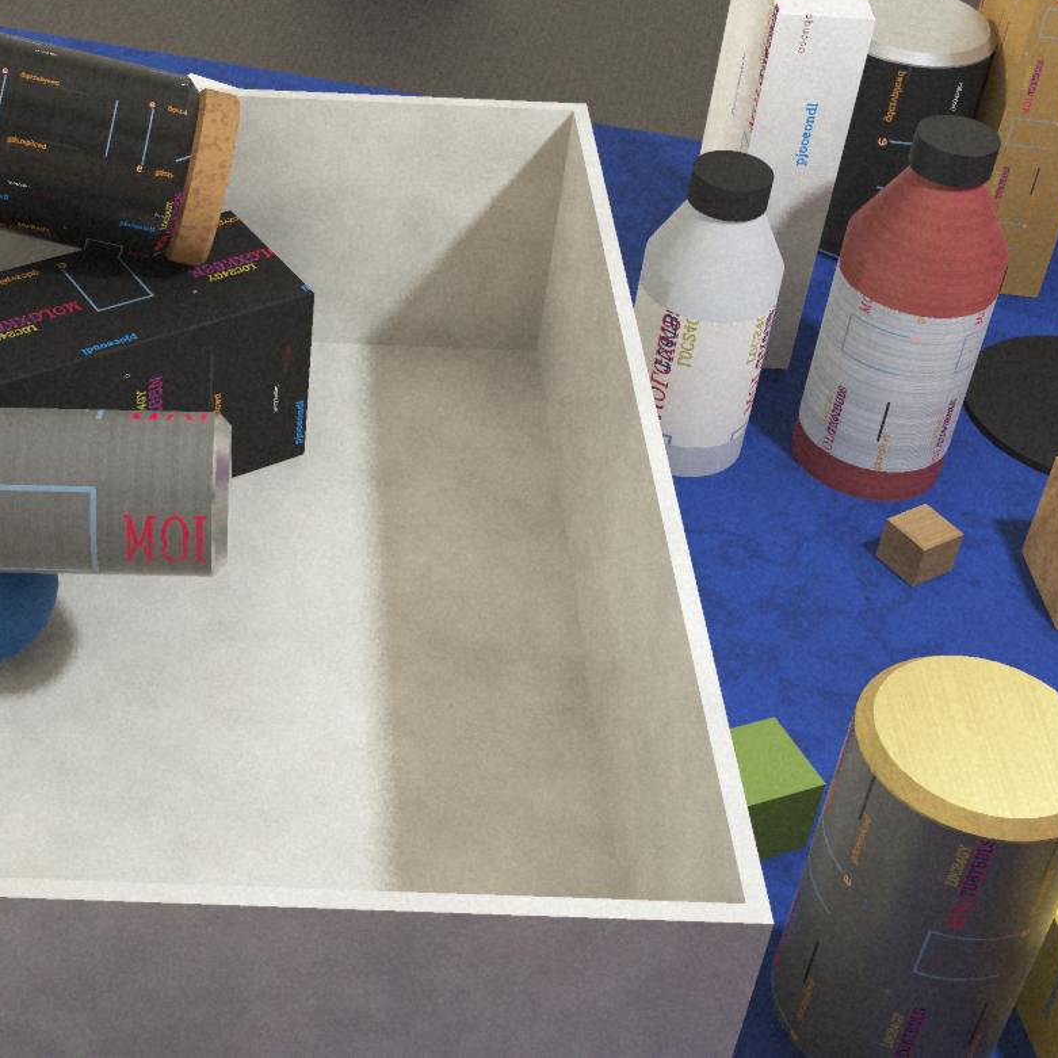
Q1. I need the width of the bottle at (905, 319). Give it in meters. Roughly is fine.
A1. 0.06

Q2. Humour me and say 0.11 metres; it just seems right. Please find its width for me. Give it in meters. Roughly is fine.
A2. 0.06

